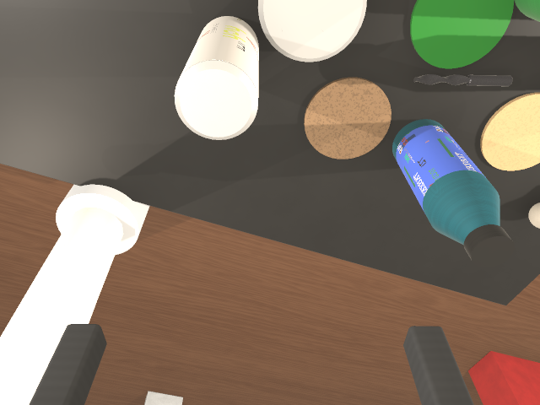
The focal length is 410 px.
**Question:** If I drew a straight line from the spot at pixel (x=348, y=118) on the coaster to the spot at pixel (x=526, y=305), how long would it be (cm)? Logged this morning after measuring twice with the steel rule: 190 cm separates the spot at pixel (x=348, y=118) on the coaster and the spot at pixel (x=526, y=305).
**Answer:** 190

